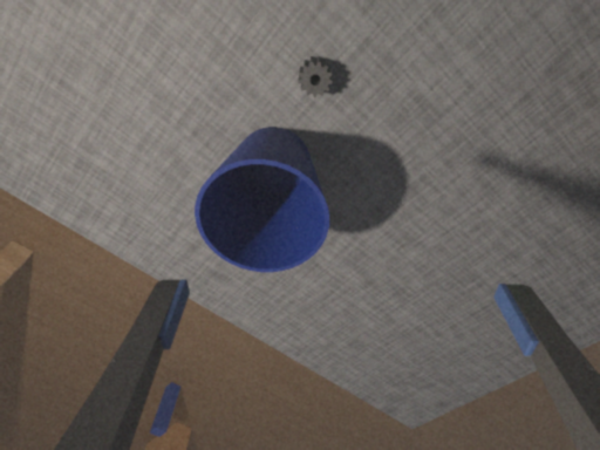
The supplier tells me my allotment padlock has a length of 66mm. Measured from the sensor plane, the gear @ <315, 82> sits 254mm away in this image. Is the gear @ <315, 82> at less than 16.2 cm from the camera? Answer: no
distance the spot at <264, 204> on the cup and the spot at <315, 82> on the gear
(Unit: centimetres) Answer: 9.7
